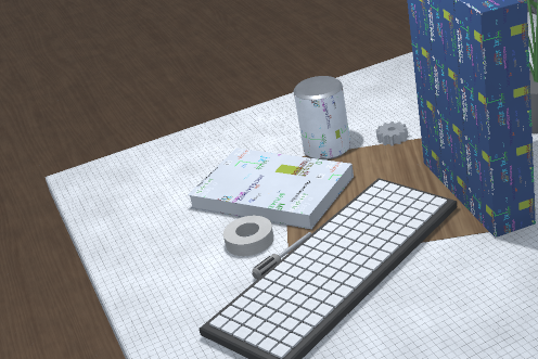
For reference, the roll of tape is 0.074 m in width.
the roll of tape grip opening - 0.074 m
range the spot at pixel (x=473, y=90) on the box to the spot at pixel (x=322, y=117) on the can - 0.369 m
